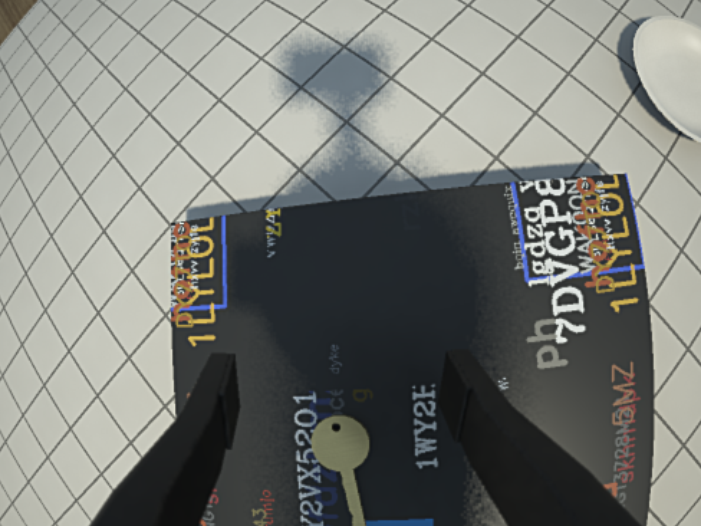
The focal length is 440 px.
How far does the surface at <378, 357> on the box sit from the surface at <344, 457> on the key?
4.6 centimetres
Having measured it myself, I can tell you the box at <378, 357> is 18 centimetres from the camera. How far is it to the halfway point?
9 centimetres
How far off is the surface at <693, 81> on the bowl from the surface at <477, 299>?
20.3 centimetres
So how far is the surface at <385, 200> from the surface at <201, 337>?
10.5 centimetres
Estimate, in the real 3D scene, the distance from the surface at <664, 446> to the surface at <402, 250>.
17.6 centimetres
